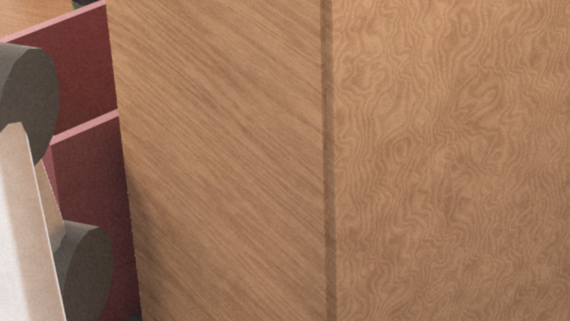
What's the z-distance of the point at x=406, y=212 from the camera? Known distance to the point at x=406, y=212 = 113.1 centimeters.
113.1 centimeters.
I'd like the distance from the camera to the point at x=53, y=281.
About 104.2 centimeters.
